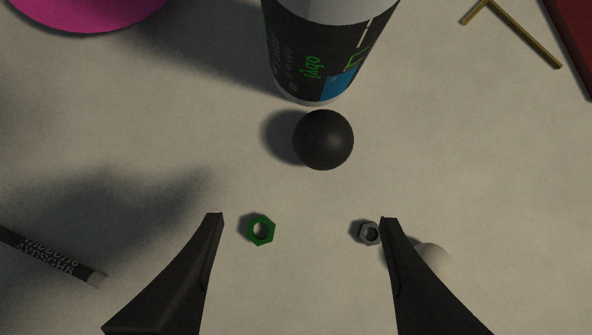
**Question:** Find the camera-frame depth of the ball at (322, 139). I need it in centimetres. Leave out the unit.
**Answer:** 19.5

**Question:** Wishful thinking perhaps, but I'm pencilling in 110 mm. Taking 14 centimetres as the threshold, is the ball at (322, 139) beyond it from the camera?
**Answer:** yes

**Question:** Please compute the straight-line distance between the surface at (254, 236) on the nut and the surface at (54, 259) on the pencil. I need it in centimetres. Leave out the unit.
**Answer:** 14.2

